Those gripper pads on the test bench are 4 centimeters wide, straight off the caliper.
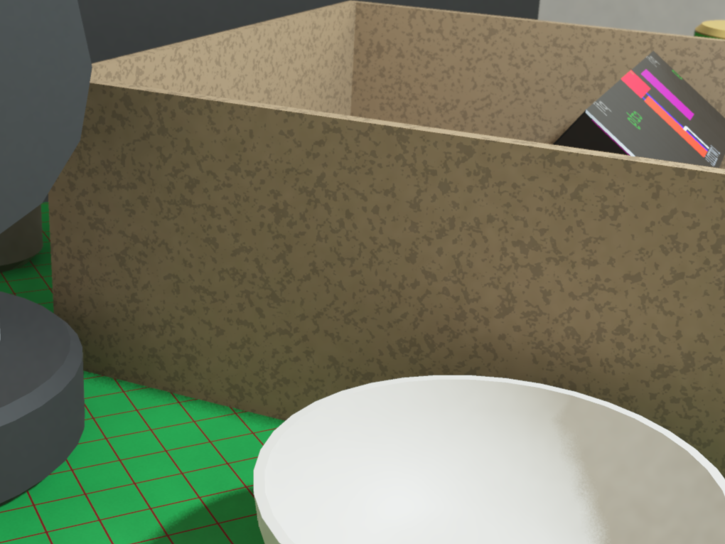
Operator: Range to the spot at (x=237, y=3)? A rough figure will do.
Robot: 92 centimeters
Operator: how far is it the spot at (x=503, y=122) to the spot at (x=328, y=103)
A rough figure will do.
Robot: 10 centimeters
